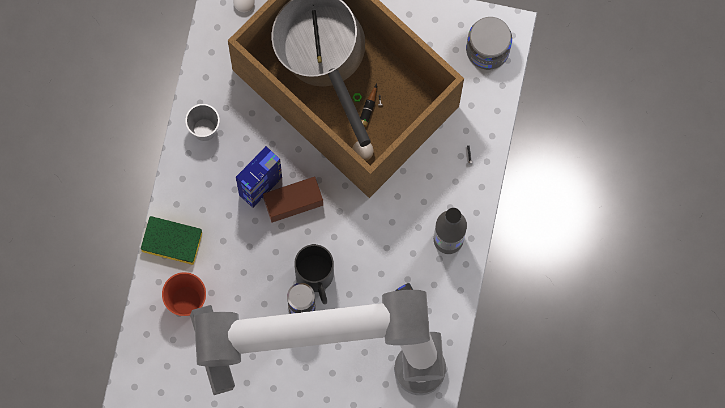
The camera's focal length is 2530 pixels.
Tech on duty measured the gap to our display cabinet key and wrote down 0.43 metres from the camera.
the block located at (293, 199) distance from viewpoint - 4.96 metres.
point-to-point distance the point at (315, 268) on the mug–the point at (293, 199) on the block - 0.14 metres.
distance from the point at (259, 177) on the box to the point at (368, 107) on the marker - 0.31 metres.
